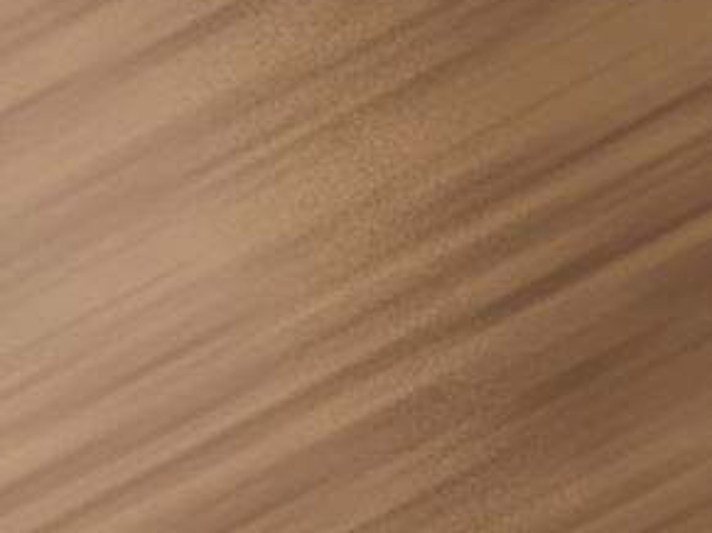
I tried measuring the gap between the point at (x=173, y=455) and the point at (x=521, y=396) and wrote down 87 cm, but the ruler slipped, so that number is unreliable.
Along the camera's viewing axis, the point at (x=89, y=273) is 23 cm out.
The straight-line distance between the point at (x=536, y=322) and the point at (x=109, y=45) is 9 cm.
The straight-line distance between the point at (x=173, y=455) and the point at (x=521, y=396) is 6 cm.
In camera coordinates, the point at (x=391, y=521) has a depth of 23 cm.
